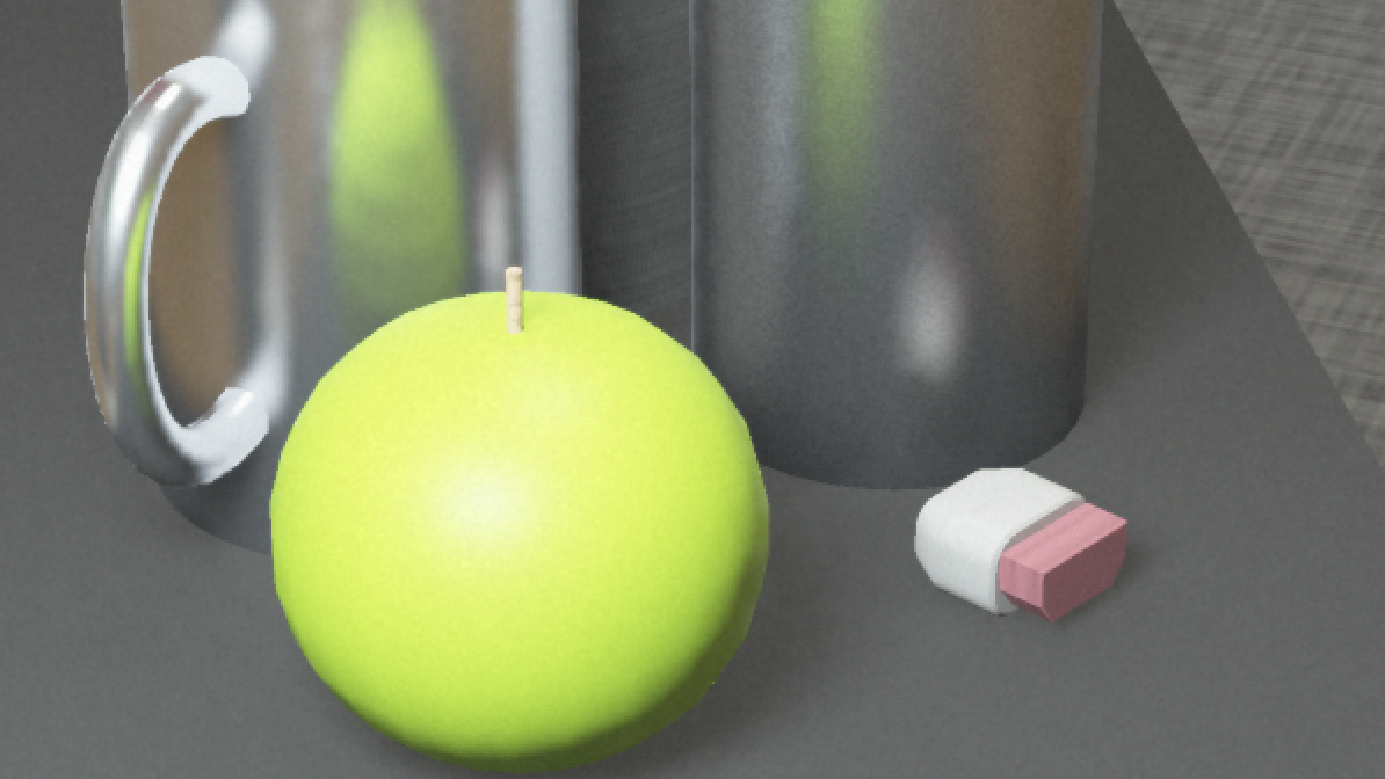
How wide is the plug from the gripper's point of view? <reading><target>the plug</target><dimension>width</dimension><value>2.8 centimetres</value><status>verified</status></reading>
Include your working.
True size ≈ 2.8 cm, as given
No estimate is needed, so the answer is 2.8 cm.
